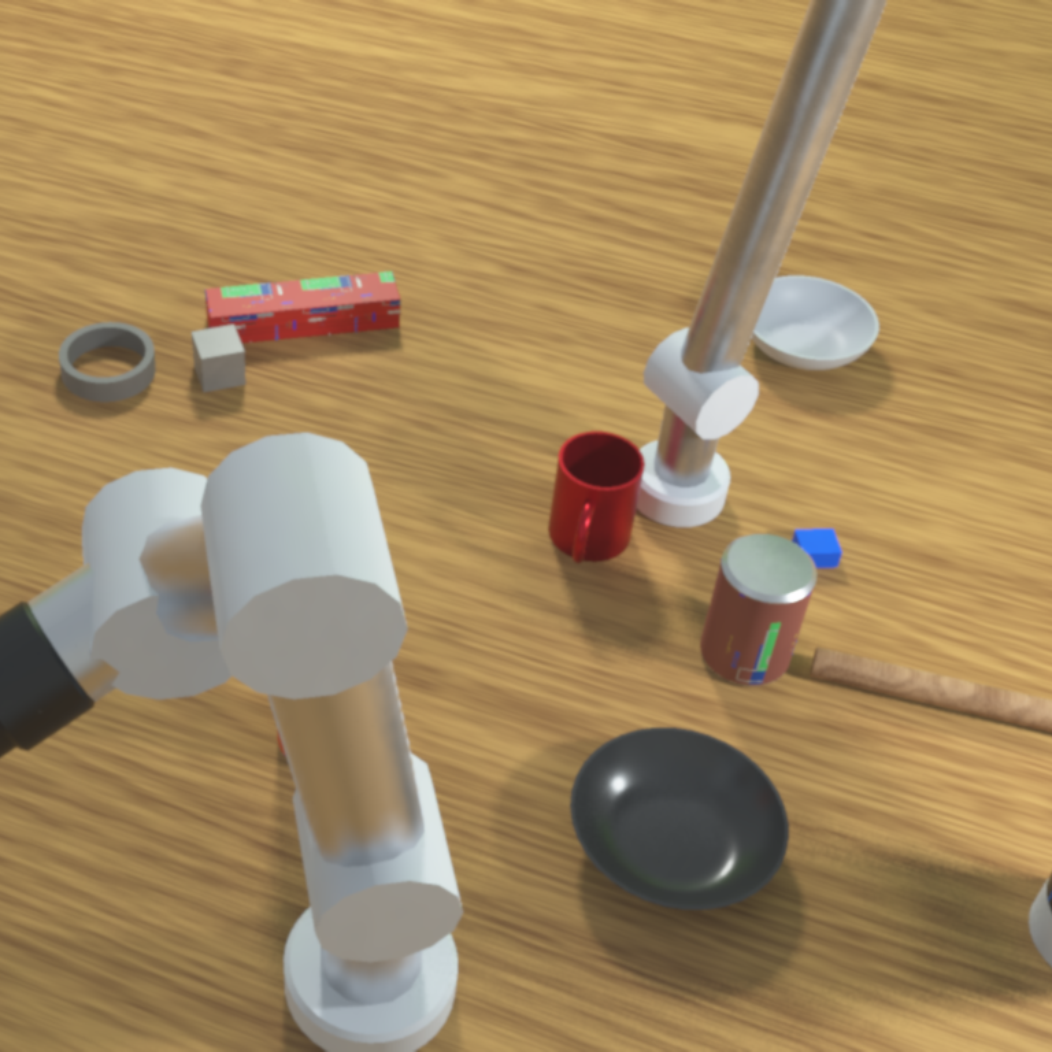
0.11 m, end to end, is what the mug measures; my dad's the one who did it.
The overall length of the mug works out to 0.11 m.
